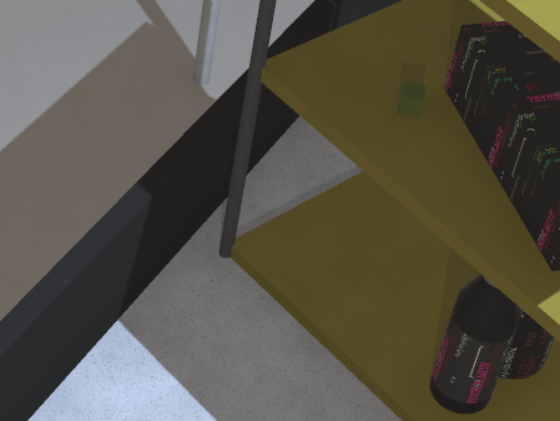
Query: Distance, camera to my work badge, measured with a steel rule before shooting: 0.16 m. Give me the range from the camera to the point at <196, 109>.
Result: 2.58 m
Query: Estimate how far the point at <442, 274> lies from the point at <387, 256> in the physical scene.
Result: 0.05 m
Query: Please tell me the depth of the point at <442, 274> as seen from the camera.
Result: 1.43 m
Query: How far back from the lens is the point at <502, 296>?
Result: 1.23 m
